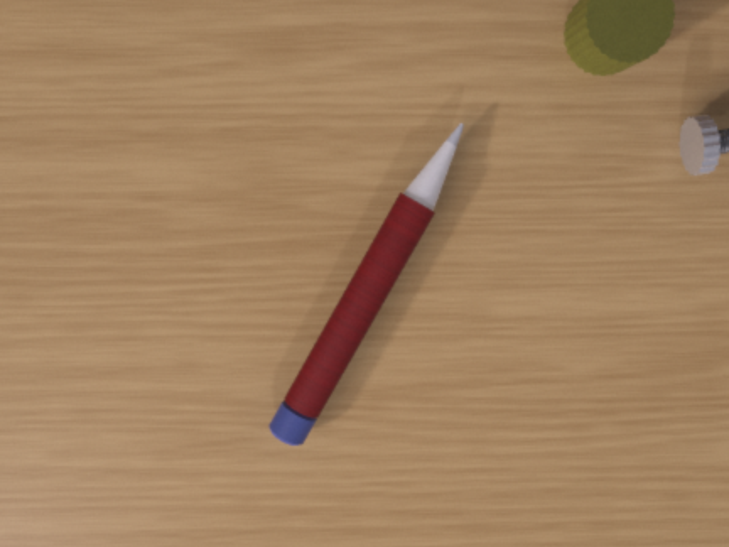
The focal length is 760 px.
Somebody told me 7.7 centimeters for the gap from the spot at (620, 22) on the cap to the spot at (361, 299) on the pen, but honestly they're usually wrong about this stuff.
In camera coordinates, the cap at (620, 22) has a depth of 17.3 centimeters.
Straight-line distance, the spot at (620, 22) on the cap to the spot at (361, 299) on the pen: 8.7 centimeters.
